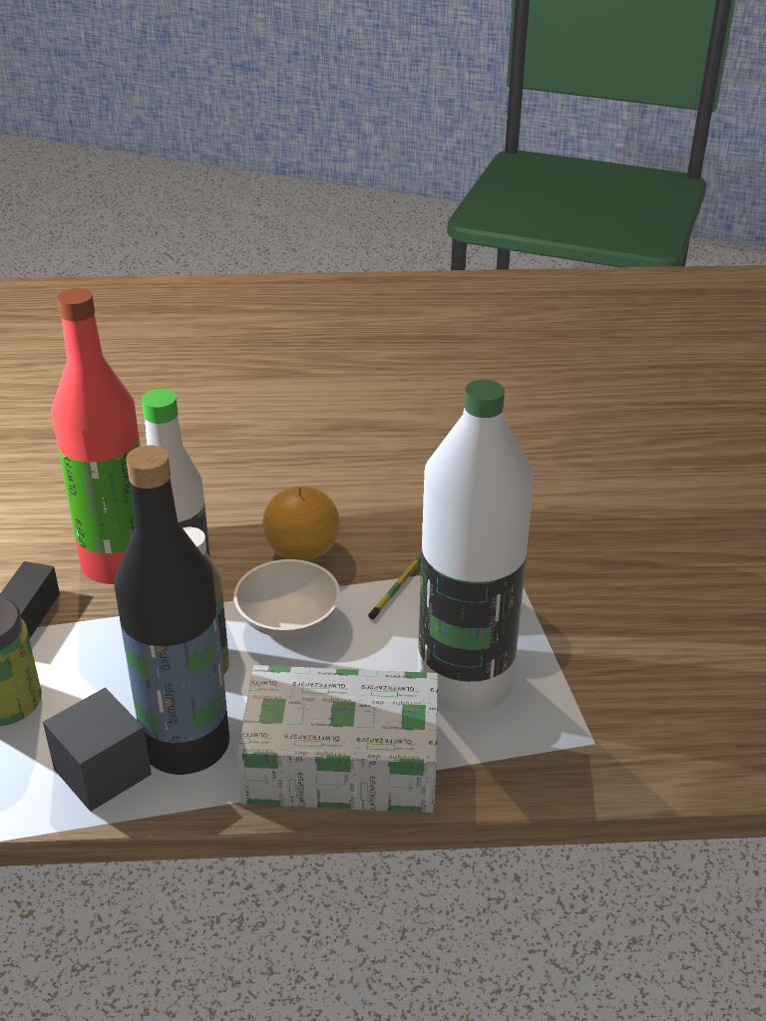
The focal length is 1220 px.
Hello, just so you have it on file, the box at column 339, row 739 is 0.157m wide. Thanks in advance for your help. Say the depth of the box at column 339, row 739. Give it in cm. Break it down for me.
True span = 15.7 cm, as given
Edge pixels: (240, 734), (436, 743)
Apparent span = √((436 − 240)² + (743 − 734)²) = 196 px
Depth = focal length × true span ÷ apparent span = 1220 × 15.7 ÷ 196 = 97.7 cm
